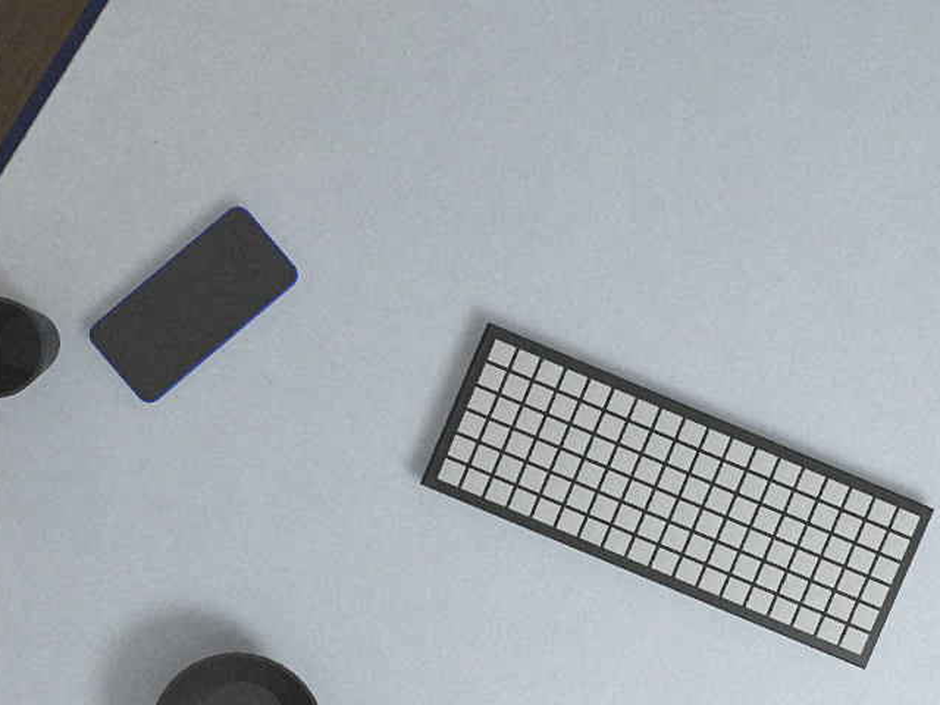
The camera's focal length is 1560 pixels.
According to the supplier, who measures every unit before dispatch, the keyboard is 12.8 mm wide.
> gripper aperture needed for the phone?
7.3 cm
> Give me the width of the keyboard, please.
I think there's been a mix-up: it looks like 12.8 cm, not 12.8 mm.
